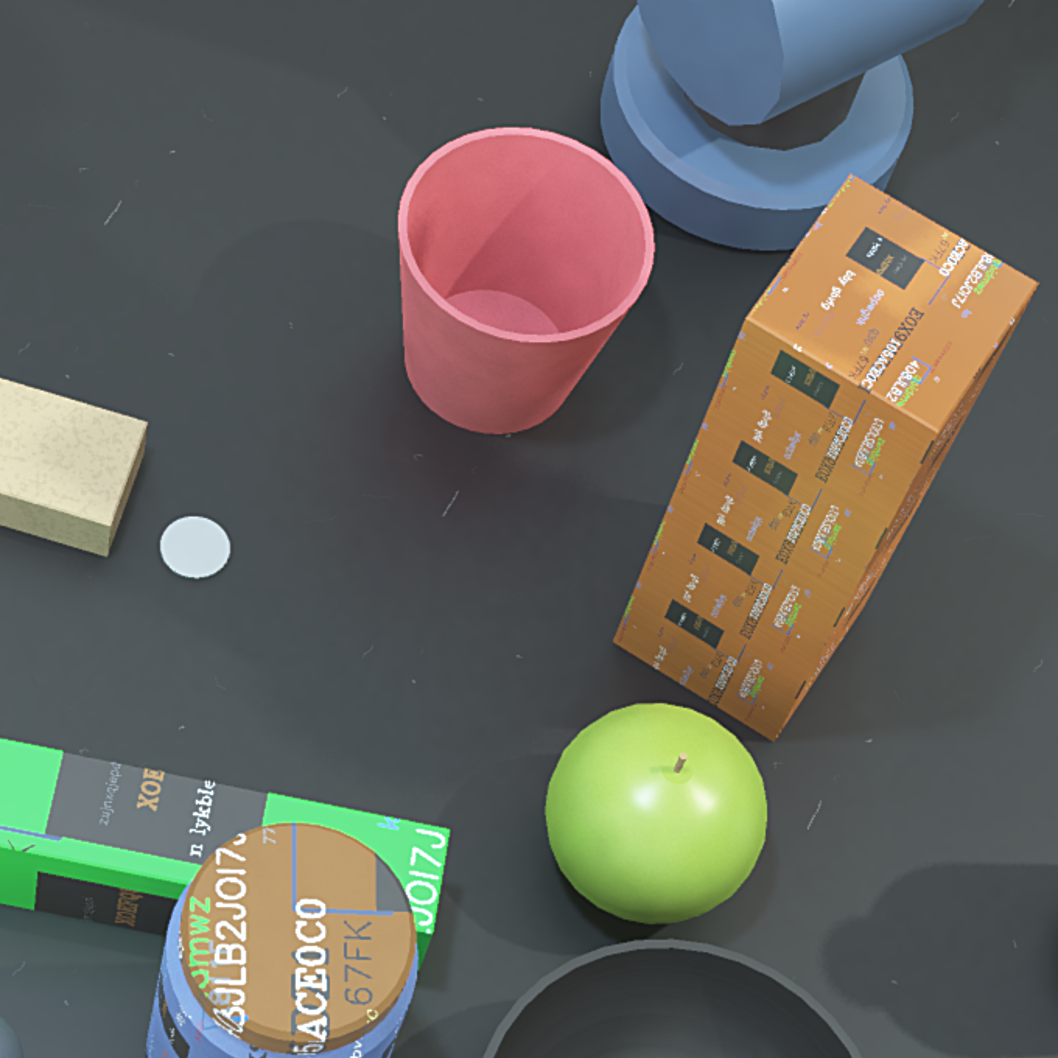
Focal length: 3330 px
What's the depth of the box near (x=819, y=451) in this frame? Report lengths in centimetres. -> It's roughly 103.3 centimeters from the lens.
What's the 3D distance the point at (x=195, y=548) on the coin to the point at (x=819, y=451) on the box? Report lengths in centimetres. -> That's roughly 25.2 centimeters.
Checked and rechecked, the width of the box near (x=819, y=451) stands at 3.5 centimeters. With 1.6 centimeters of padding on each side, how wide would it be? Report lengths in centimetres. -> That would be 6.7 centimeters.
